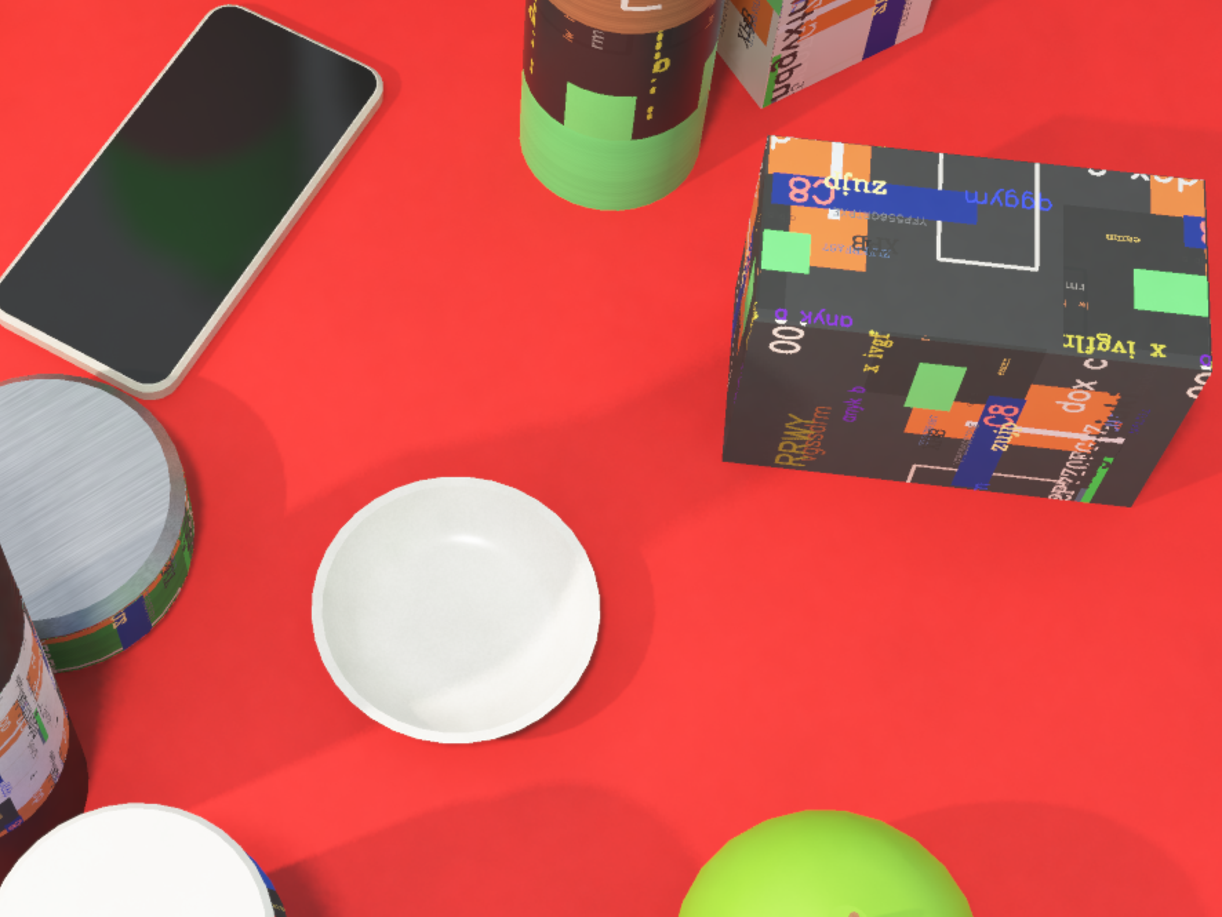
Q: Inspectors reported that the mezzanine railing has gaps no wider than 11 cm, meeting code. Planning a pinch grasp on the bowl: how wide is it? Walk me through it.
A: Distance from the camera ~ 67.0 cm
Opposite edges: (312, 610), (599, 610)
Apparent size = 599 - 312 = 287 px
Focal length ~ 2320 px
True size = distance from the camera * apparent size / focal length = 67.0 * 287 / 2320 = 8.3 cm
